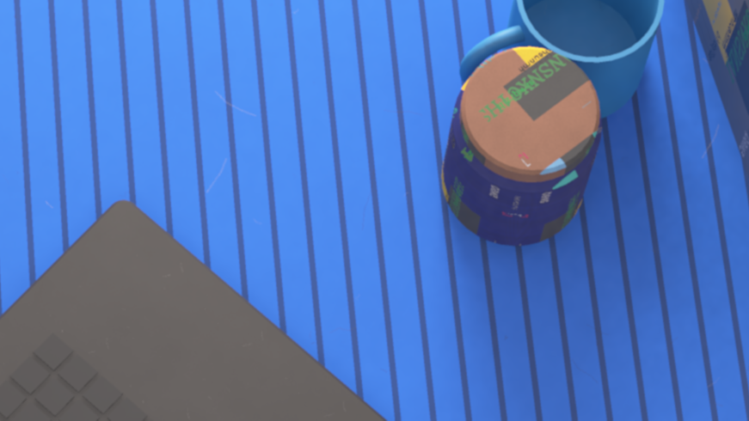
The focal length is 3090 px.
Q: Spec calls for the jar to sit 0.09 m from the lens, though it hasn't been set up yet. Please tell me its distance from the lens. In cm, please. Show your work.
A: Real size ≈ 8.2 cm
Edges: (450, 126), (592, 166)
Size in the image = √((592 - 450)² + (166 - 126)²) = 148 px
Depth = focal length · real size / size in the image = 3090 · 8.2 / 148 = 171.2 cm
